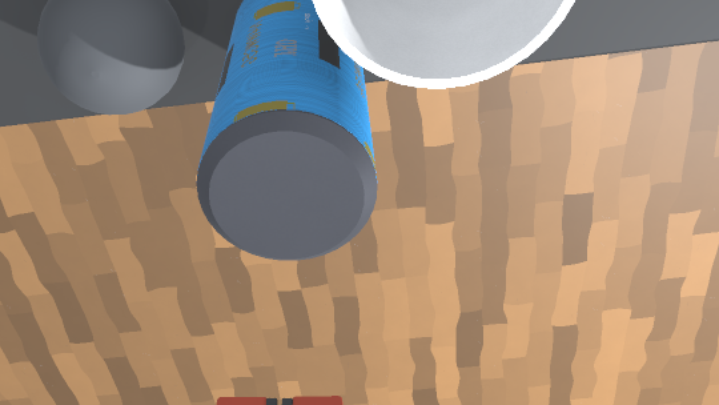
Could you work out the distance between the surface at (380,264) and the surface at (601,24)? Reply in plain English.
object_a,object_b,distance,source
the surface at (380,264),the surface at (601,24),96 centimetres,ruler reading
The answer is 96 centimetres.
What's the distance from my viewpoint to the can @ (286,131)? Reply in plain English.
Depth: 20 centimetres.
